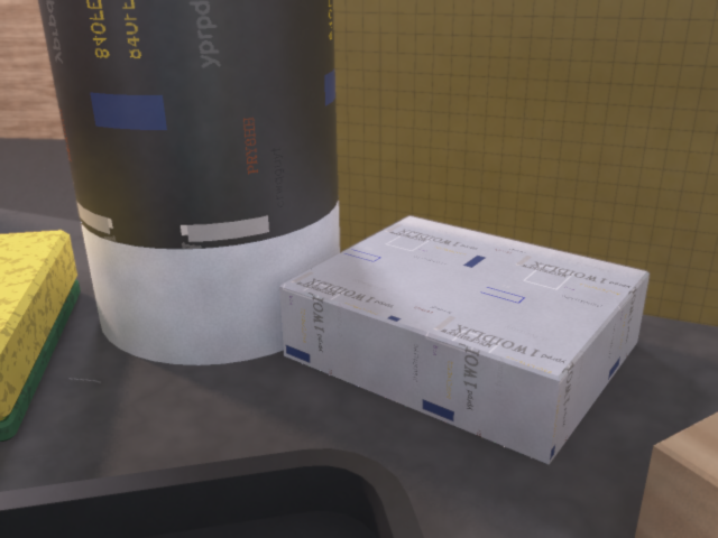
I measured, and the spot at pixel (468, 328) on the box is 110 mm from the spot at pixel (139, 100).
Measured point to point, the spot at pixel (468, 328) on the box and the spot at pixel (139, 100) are 110 mm apart.
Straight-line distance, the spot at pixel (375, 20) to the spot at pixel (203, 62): 454 mm.
